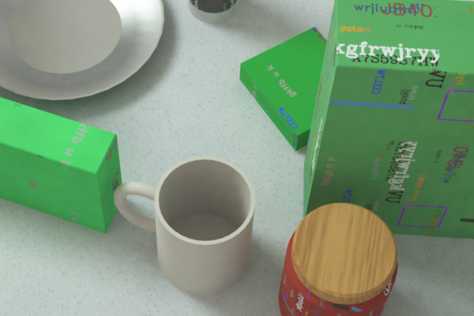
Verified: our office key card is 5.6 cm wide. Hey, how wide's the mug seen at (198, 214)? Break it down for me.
Depth ≈ 74.2 cm
Edges: (157, 248), (251, 183)
Apparent size = √((251 - 157)² + (248 - 183)²) = 114 px
Focal length ≈ 1000 px
True size = depth × apparent size / focal length = 74.2 × 114 / 1000 = 8.5 cm
